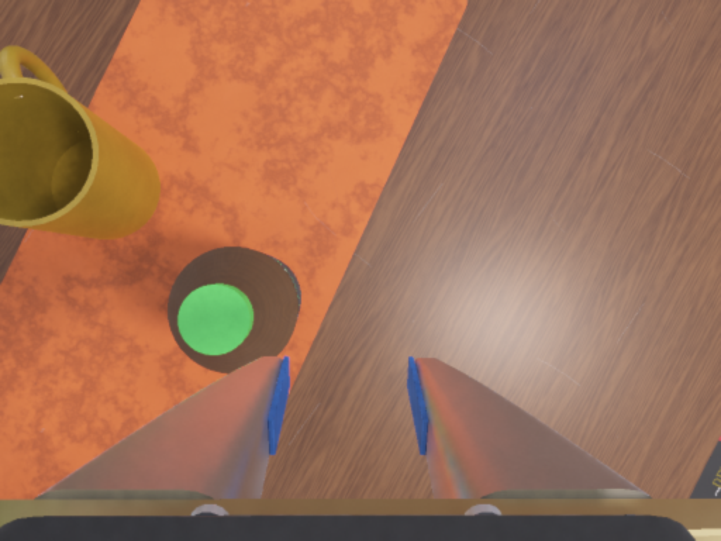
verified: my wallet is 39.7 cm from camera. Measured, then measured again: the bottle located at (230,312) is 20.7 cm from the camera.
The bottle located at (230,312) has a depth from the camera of 20.7 cm.
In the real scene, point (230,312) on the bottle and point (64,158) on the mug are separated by 24.5 cm, point to point.
